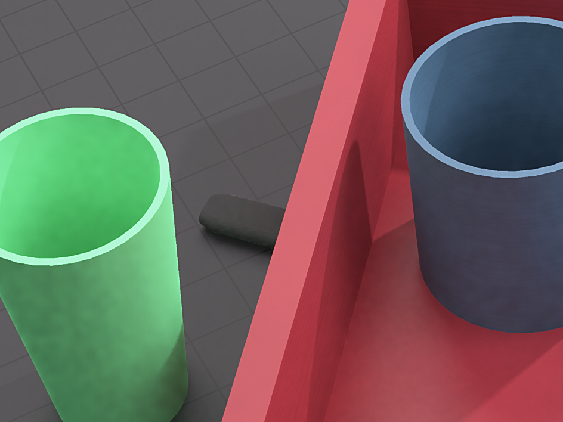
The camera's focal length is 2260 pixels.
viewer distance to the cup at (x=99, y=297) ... 75.4 centimetres
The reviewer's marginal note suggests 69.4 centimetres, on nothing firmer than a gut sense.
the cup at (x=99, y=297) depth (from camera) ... 75.4 centimetres
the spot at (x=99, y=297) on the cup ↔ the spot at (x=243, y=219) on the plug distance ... 13.9 centimetres
